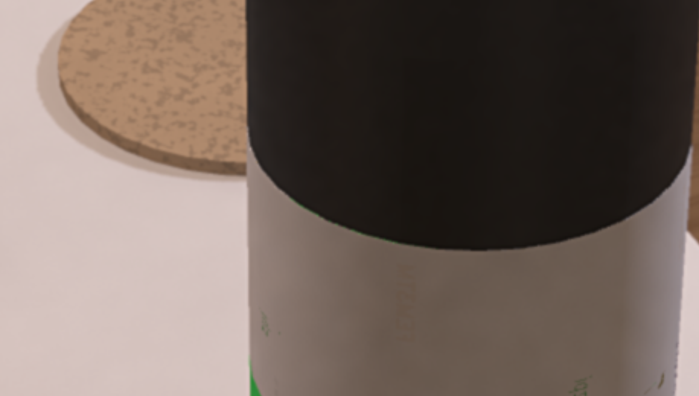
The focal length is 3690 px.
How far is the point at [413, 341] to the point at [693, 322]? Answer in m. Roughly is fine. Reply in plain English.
roughly 0.24 m
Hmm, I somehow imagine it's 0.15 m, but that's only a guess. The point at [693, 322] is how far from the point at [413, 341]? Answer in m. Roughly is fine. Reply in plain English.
Approximately 0.24 m.
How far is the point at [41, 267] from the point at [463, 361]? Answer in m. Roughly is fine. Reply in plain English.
Around 0.26 m, point to point.
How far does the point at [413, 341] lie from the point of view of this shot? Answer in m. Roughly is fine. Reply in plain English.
Roughly 0.61 m.
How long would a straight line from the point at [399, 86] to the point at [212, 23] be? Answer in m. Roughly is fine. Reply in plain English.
They're about 0.36 m apart.
